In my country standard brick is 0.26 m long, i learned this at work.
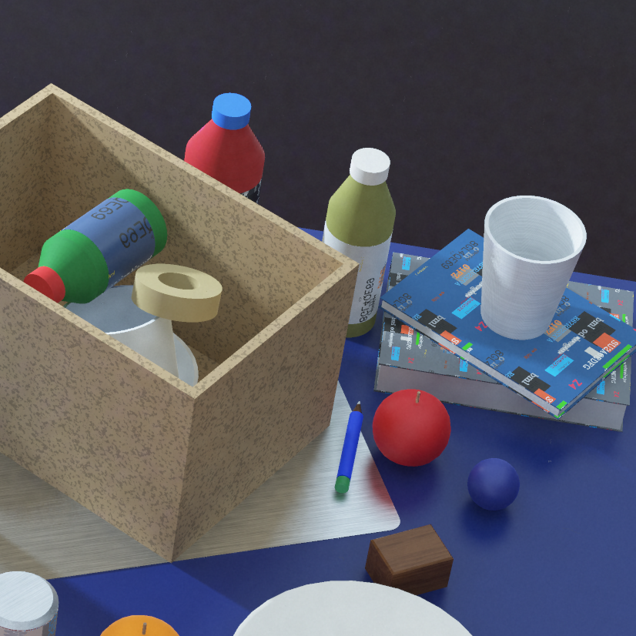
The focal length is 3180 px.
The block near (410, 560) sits 2.34 m from the camera.
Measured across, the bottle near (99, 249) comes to 0.06 m.
